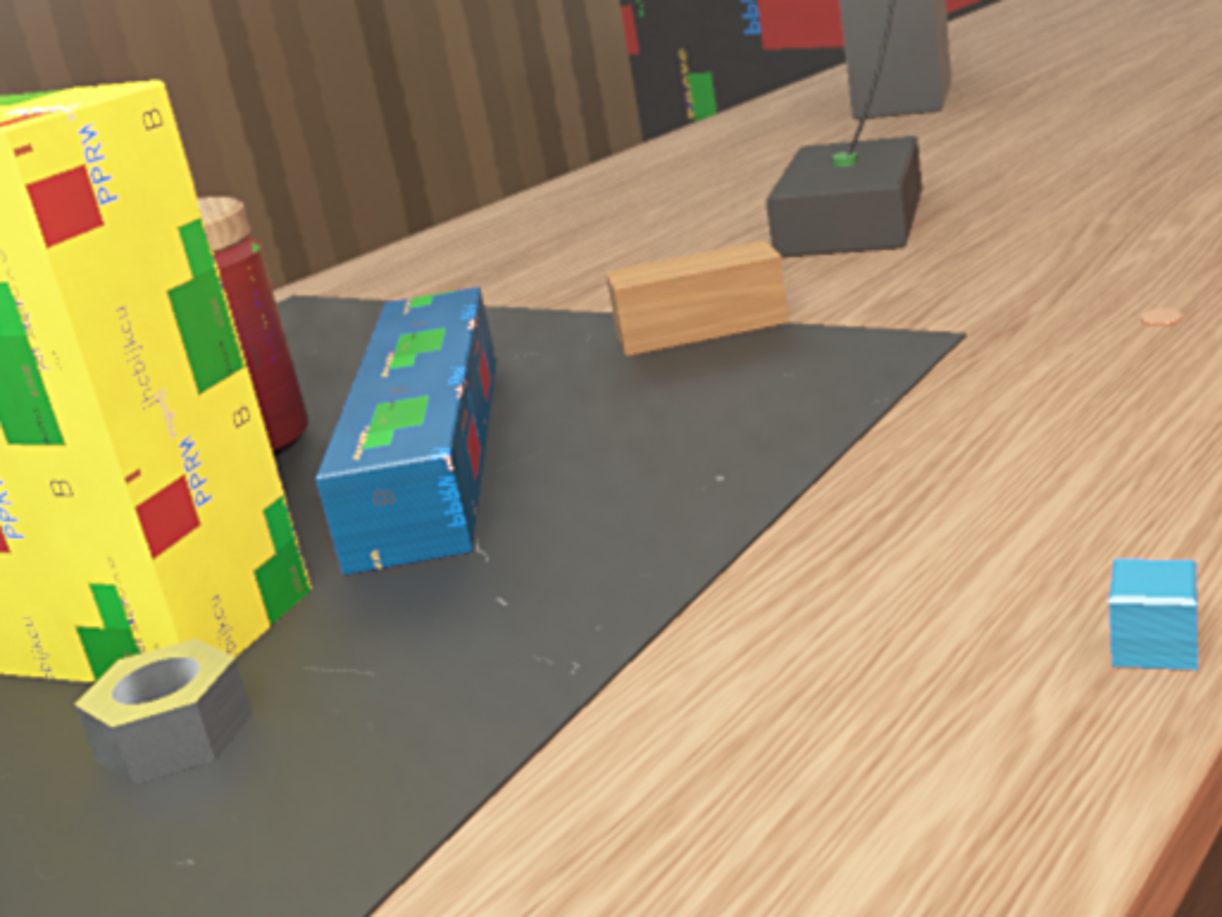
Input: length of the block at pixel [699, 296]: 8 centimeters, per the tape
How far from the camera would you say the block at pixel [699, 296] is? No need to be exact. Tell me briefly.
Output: The camera is 65 centimeters from the block at pixel [699, 296].
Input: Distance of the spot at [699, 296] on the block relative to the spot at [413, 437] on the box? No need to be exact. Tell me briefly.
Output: I get 19 centimeters.
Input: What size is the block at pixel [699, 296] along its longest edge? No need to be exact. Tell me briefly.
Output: It's 8 centimeters long.
